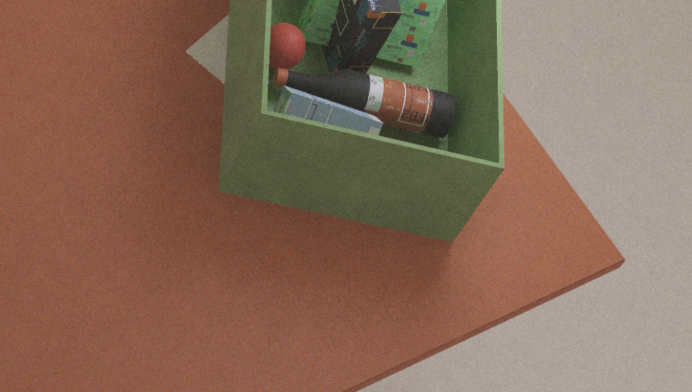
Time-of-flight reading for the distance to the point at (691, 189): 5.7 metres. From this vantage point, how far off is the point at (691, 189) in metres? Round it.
5.7 metres

